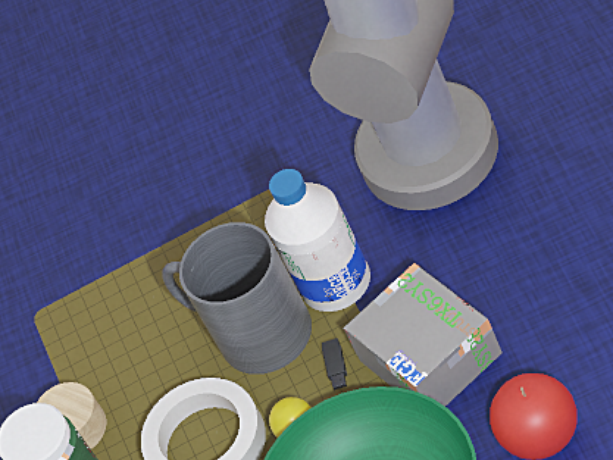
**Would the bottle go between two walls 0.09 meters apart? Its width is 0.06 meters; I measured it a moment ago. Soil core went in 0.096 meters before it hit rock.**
Yes.

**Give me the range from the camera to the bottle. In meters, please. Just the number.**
1.9

